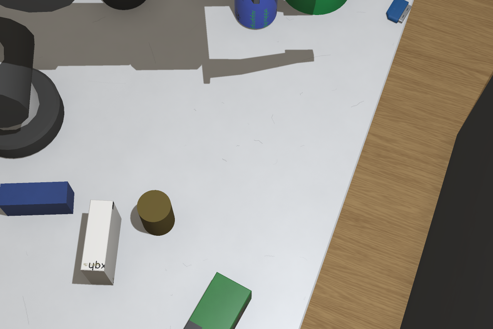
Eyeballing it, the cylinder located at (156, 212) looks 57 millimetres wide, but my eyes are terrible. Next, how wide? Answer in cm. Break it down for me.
Distance ≈ 90.8 cm
Edges: (140, 218), (171, 207)
Apparent size = √((171 − 140)² + (218 − 207)²) = 33 px
Focal length ≈ 760 px
Actual size = distance × apparent size ÷ focal length = 90.8 × 33 ÷ 760 = 3.9 cm
